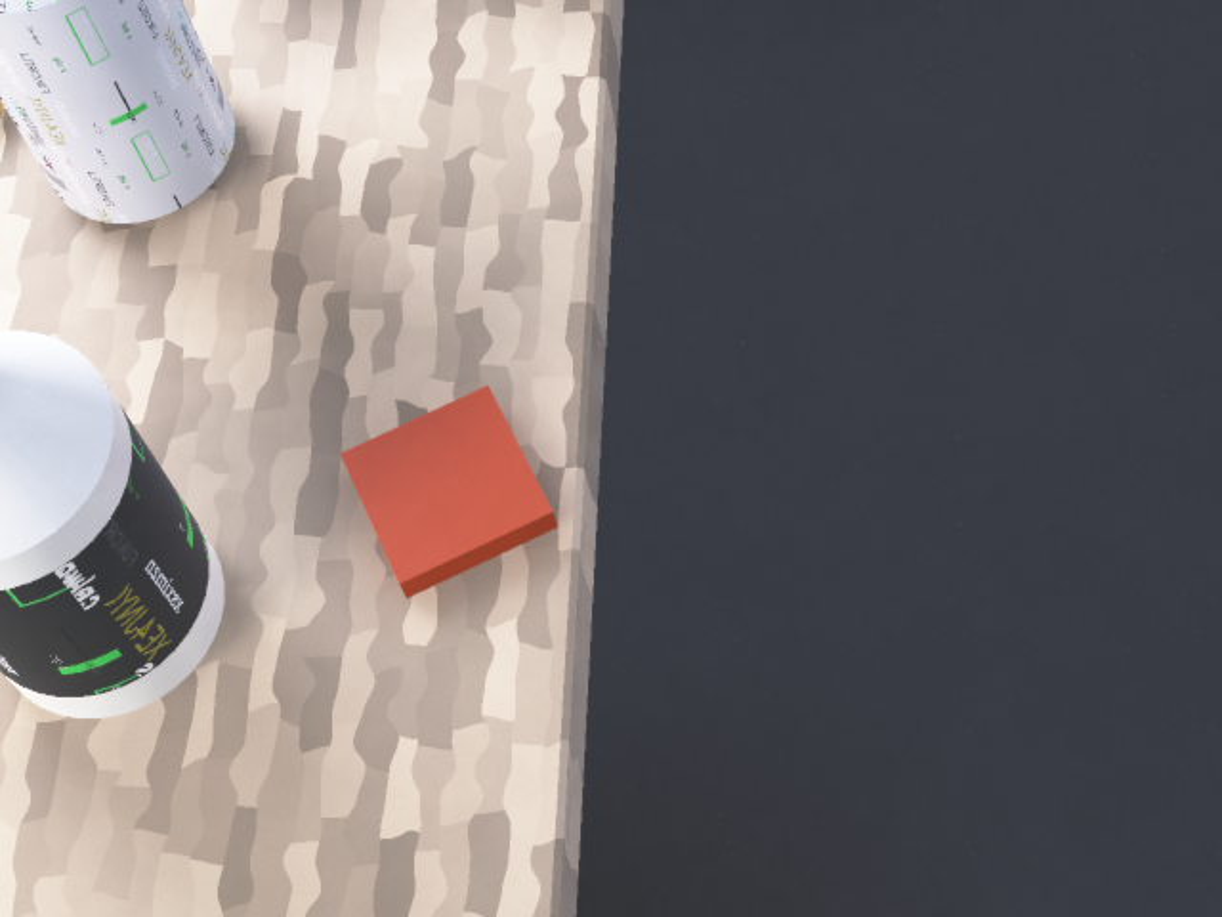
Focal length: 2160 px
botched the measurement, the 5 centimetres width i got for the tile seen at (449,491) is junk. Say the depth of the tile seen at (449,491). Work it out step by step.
Real size ≈ 4.6 cm
Edges: (372, 526), (523, 456)
Apparent size = √((523 - 372)² + (526 - 456)²) = 166 px
Depth = focal length × real size / apparent size = 2160 × 4.6 / 166 = 59.9 cm
